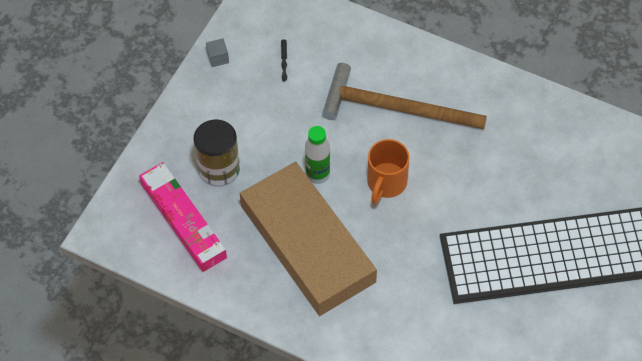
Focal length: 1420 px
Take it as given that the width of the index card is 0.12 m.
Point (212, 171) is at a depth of 2.5 m.
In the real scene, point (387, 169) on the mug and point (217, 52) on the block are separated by 0.4 m, point to point.
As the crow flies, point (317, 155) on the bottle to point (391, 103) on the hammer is 0.2 m.
